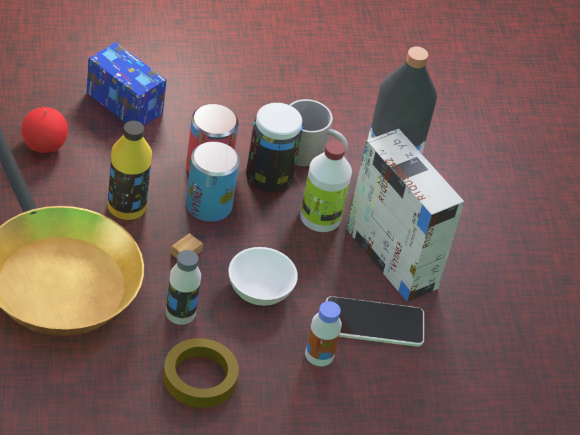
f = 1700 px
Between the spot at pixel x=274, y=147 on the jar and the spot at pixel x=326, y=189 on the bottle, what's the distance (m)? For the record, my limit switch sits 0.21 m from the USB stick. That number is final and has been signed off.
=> 0.11
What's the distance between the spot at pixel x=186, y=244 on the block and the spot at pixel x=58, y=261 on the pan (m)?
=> 0.2
